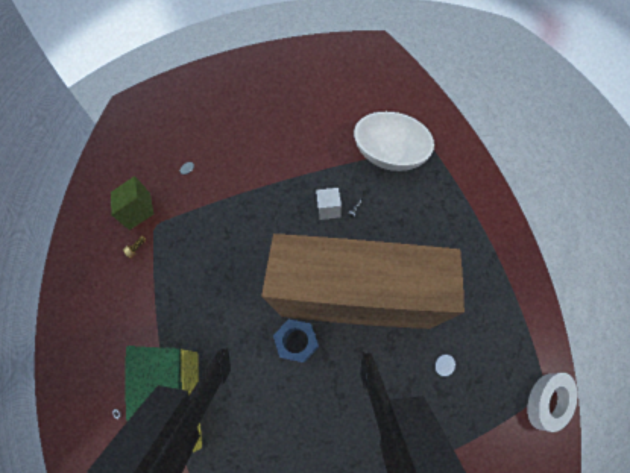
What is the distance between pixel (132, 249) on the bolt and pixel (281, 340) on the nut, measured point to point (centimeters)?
Just about 21 cm.
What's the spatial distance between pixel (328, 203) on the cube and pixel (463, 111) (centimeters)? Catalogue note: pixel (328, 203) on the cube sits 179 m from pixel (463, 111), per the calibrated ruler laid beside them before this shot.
About 179 cm, going by the photo. Is 179 m a typo?
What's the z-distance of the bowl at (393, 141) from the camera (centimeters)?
That's 31 cm.
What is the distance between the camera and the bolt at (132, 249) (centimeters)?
That's 27 cm.
